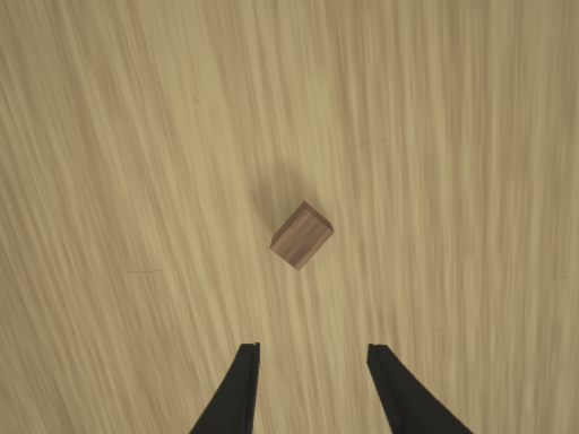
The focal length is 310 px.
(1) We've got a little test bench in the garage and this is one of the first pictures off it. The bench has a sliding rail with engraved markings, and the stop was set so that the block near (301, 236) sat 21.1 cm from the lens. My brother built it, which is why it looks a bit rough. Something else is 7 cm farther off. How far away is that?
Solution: 28.1 cm.
